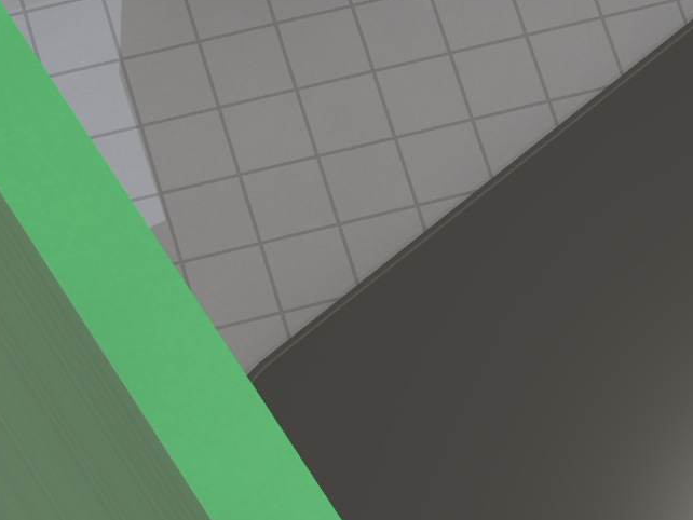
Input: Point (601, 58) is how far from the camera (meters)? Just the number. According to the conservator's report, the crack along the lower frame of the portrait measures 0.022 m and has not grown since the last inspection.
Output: 0.736
